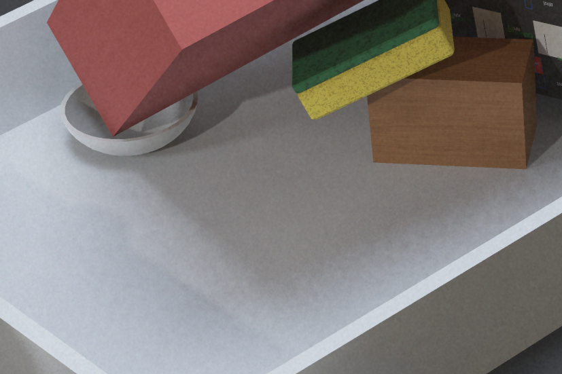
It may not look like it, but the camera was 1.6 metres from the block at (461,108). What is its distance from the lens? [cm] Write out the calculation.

Depth = 160.0 cm (from the question)
So the depth is 160.0 cm.
